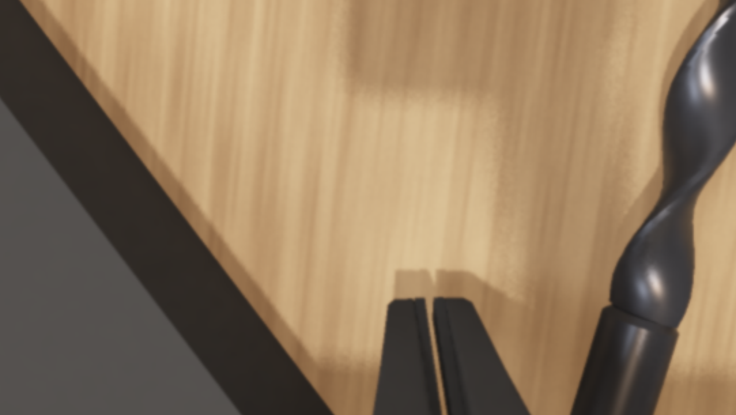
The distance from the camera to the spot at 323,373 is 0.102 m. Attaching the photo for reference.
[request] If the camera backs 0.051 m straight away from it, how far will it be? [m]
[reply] 0.153 m.
